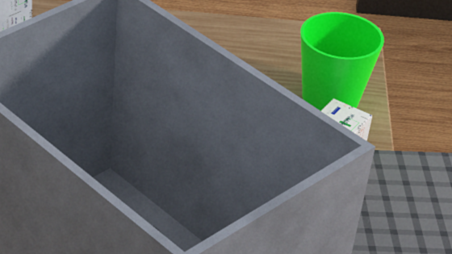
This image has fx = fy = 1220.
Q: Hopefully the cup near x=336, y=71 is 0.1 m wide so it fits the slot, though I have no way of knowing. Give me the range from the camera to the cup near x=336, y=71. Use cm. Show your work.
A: Physical span ≈ 7.6 cm
Edges: (301, 61), (375, 61)
Apparent span = 375 − 301 = 74 px
Depth = focal length × physical span ÷ apparent span = 1220 × 7.6 ÷ 74 = 125.3 cm
